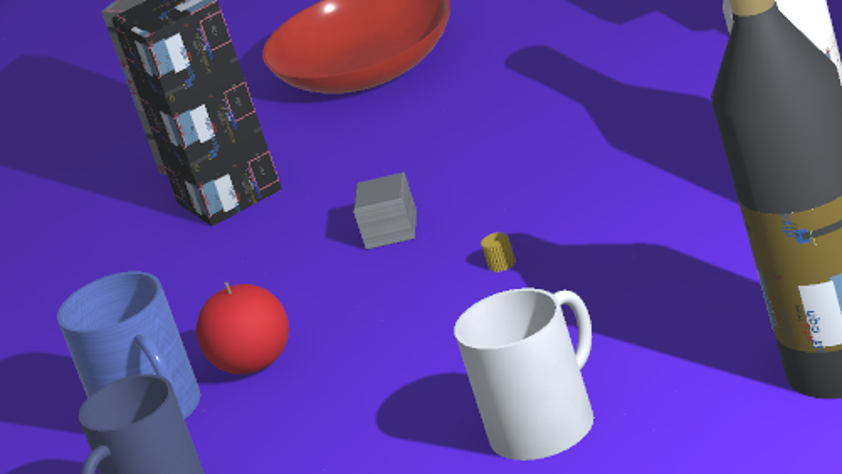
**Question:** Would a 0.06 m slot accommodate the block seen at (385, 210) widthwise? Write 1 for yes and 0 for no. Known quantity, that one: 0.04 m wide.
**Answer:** 1

